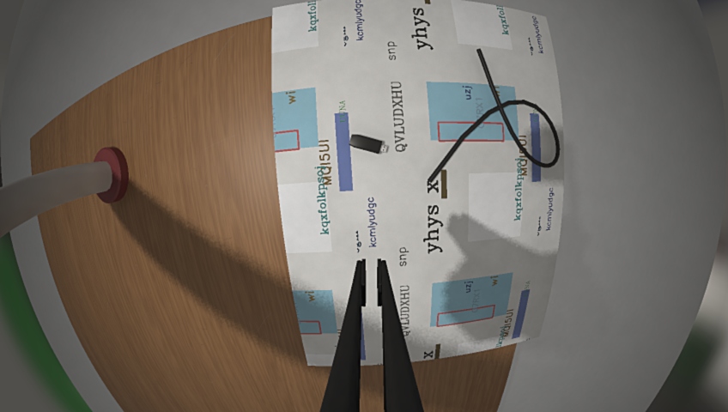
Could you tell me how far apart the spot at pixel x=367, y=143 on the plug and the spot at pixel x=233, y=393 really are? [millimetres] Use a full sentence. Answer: Between the spot at pixel x=367, y=143 on the plug and the spot at pixel x=233, y=393, the distance is 493mm.
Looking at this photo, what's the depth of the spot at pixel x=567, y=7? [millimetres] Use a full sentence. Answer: The spot at pixel x=567, y=7 is at a depth of 943mm.
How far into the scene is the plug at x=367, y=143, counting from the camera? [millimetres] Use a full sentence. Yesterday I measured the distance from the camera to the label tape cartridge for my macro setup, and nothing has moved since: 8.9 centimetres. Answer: The scene depth at the plug at x=367, y=143 is 295mm.
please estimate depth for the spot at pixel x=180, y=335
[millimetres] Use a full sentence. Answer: The camera sees the spot at pixel x=180, y=335 at a depth of 359mm.
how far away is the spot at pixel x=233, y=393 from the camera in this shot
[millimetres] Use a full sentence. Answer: The z-distance from the camera to the spot at pixel x=233, y=393 is 382mm.
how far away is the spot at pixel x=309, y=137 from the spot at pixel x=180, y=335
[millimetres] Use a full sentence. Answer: As the crow flies, the spot at pixel x=180, y=335 to the spot at pixel x=309, y=137 is 399mm.
